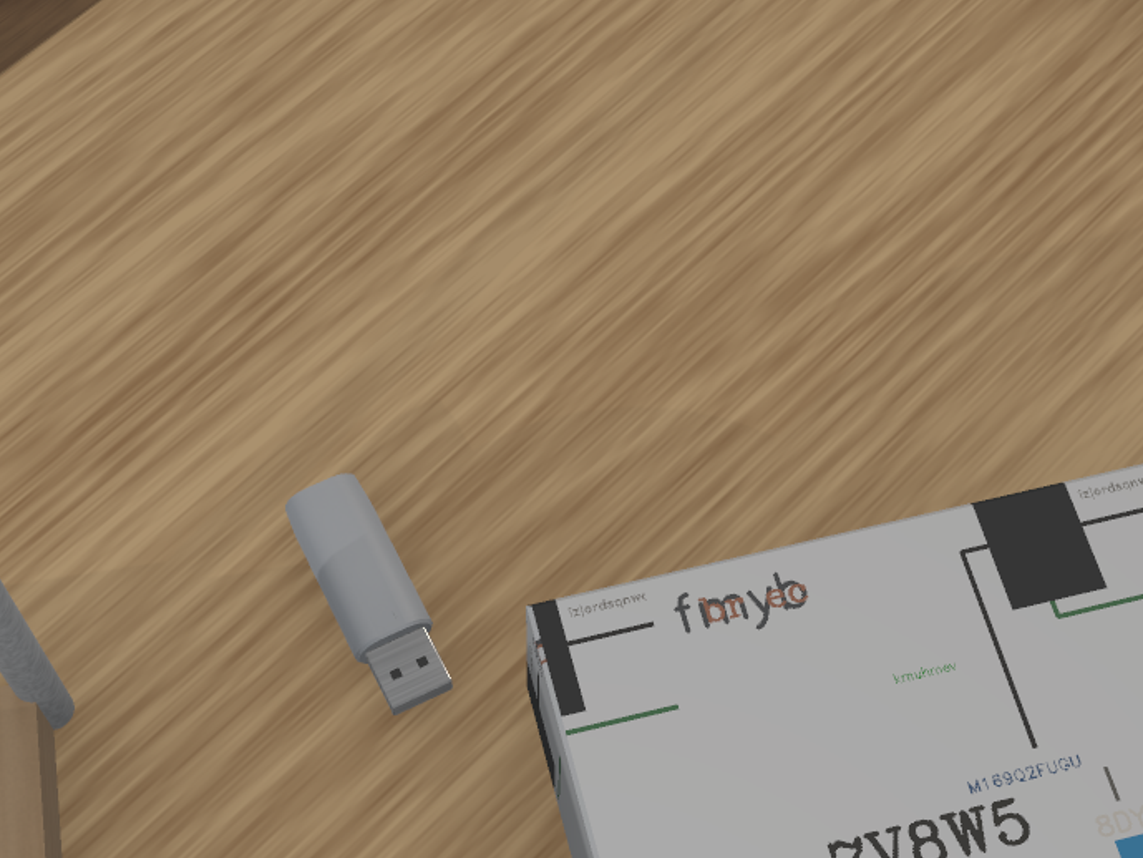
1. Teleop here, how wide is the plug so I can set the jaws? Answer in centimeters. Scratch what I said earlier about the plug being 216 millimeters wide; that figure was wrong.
I'd estimate 1.5 cm.
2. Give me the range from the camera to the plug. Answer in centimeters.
It's roughly 37 cm from the lens.
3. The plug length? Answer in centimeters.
Around 4.6 cm, longest side.
